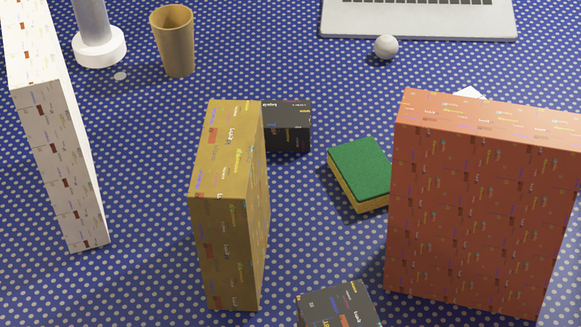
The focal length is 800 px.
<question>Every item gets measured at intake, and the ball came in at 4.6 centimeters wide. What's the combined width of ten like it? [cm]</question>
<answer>46 cm</answer>
